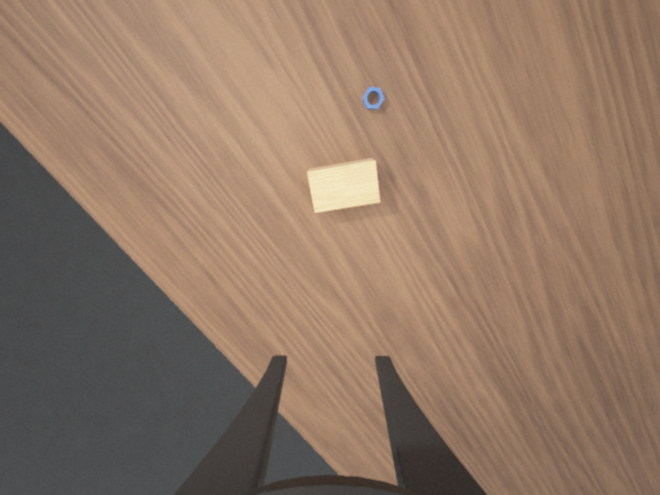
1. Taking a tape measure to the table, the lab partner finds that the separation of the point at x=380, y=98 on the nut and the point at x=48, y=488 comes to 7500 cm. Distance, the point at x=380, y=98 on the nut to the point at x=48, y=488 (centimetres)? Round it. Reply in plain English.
That 7500 cm doesn't fit this picture. I'd estimate 256 cm.
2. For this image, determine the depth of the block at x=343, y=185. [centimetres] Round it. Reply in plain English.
It's 21 cm away.
